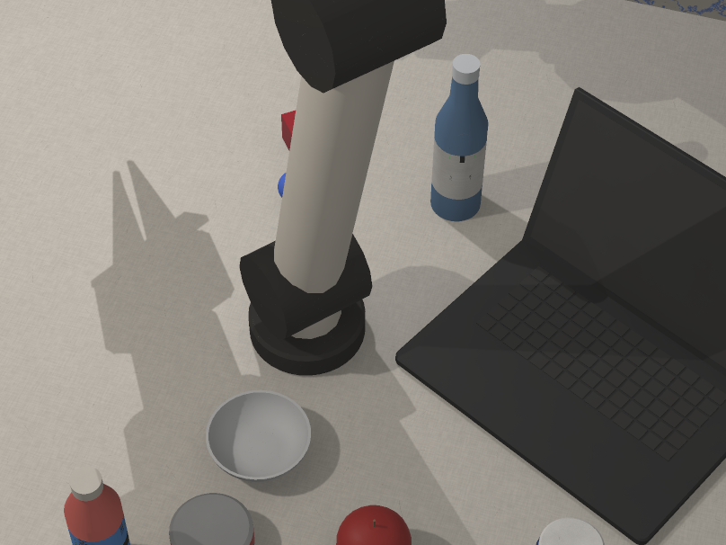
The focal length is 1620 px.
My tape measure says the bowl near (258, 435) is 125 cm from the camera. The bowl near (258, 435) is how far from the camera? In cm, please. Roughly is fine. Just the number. 125
